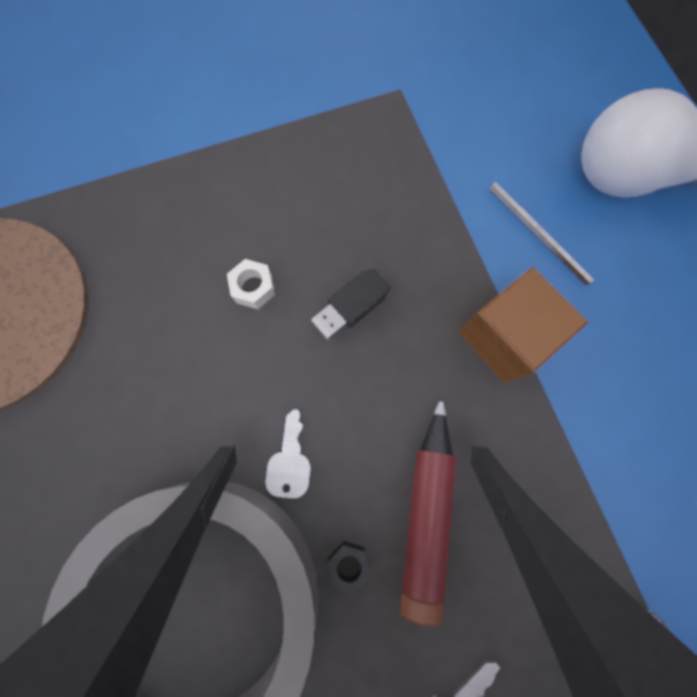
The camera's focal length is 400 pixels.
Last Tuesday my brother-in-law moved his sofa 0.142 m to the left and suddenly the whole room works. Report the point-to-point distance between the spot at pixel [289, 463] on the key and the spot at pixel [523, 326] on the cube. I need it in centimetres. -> Approx. 11.5cm.
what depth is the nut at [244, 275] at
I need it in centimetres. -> Approx. 19.5cm.
